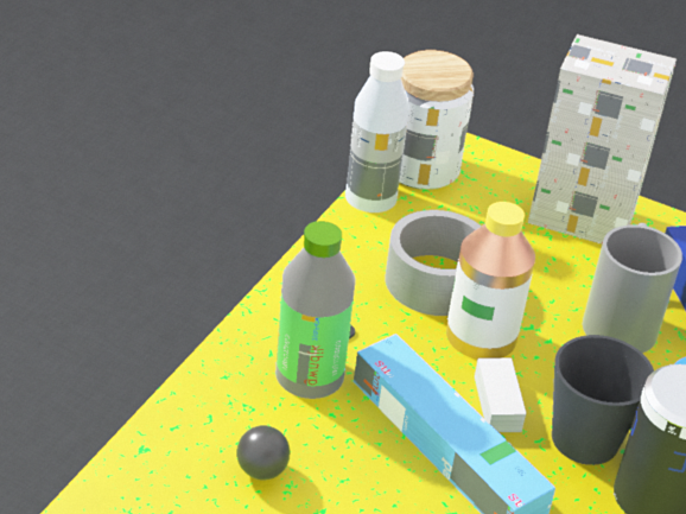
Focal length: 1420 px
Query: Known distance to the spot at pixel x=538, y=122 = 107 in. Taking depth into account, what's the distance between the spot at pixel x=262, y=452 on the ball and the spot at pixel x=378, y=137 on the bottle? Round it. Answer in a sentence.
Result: A straight line from the spot at pixel x=262, y=452 on the ball to the spot at pixel x=378, y=137 on the bottle would be 15 in long.
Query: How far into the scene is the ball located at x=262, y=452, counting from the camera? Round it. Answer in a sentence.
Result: The range from the camera to the ball located at x=262, y=452 is 43 in.
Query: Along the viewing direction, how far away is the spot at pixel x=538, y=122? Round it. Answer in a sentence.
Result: The distance between the lens and the spot at pixel x=538, y=122 is 107 in.
